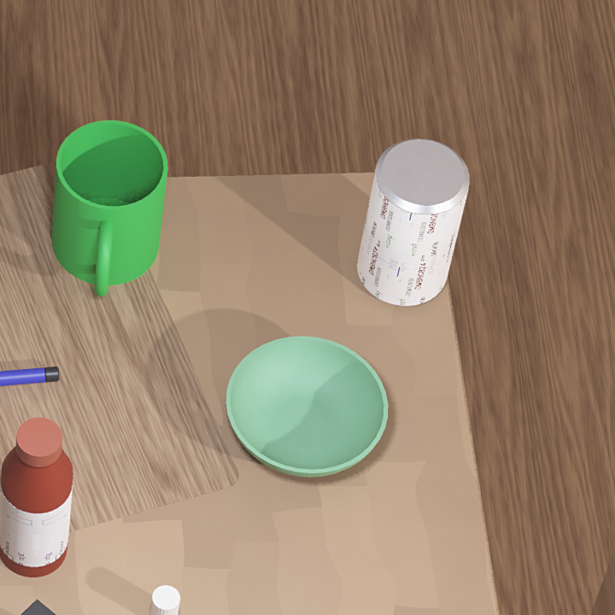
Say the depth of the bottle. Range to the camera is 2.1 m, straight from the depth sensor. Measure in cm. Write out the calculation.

Depth: about 210.0 cm (given)
Answer: 210.0 cm
